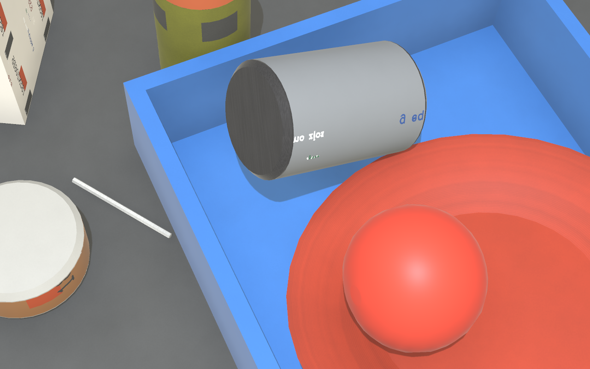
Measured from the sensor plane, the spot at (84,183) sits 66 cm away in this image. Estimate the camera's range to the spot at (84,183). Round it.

66 cm

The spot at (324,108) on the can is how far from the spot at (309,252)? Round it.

approx. 9 cm

